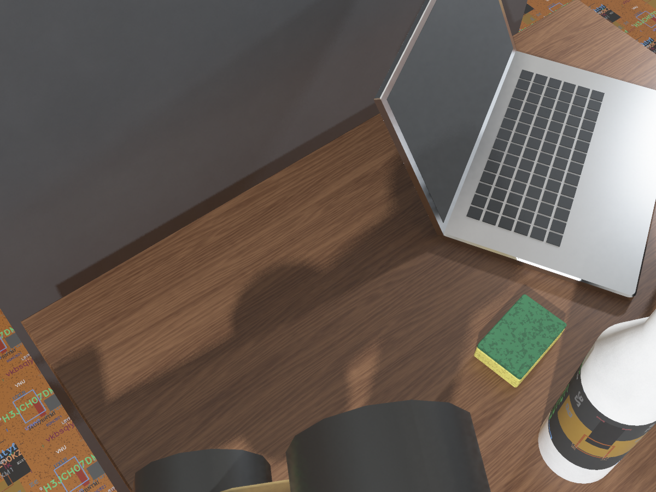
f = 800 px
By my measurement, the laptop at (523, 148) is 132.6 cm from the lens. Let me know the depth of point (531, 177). It's 129.3 cm away.
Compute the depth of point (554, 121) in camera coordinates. 136 cm from the camera.
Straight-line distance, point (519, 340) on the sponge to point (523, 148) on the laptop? It comes to 36.8 cm.
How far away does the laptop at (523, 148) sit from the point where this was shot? It's 132.6 cm away.
